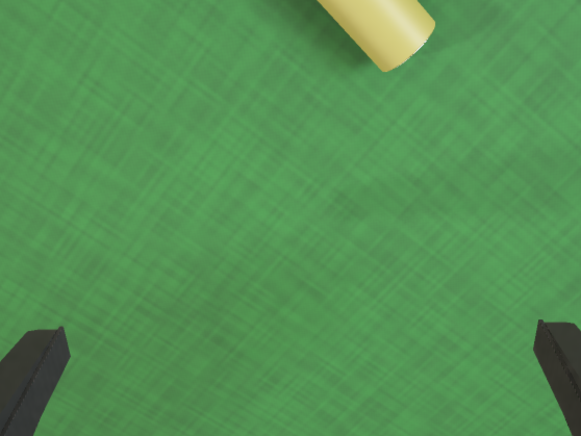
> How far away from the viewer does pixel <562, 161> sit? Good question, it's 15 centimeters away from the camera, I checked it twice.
15 centimeters
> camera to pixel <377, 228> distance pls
15.9 centimeters
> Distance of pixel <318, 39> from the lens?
14 centimeters
